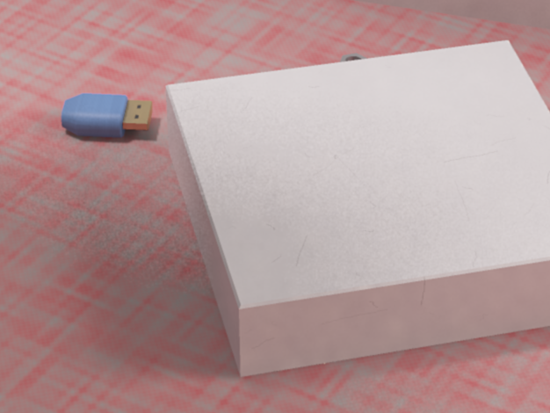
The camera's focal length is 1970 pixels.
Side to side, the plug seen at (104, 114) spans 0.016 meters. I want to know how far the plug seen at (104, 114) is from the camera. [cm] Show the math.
Real size ~ 1.6 cm (from the question)
Edges: (105, 137), (107, 94)
Size in pixels = sqrt((107 - 105)**2 + (137 - 94)**2) = 43 px
Distance from the camera = focal length * real size / size in pixels = 1970 * 1.6 / 43 = 73.3 cm
